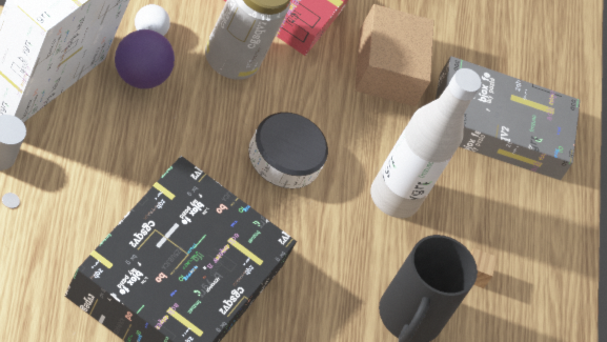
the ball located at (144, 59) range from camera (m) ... 2.8
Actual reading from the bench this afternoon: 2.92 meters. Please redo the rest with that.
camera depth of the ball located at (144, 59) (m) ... 2.92
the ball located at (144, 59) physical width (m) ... 0.07
